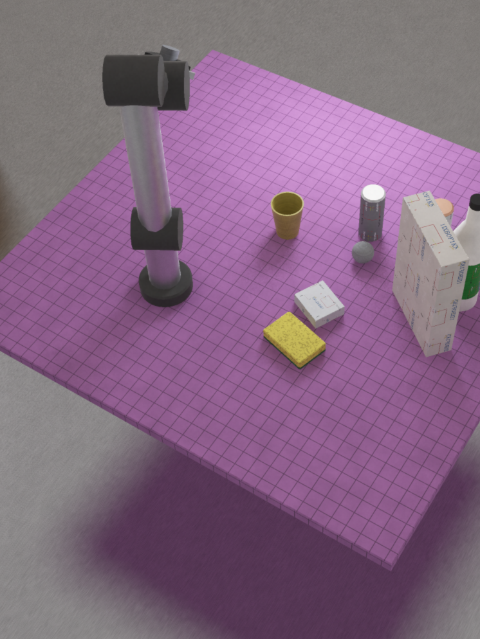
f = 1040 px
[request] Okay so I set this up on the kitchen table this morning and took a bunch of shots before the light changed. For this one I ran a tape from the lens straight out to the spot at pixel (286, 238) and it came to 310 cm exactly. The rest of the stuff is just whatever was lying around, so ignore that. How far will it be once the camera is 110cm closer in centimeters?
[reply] 200cm
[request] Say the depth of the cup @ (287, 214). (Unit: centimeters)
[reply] 311cm
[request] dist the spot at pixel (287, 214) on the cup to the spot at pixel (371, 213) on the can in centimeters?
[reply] 27cm
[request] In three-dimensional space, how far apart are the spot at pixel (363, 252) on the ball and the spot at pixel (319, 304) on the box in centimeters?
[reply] 21cm
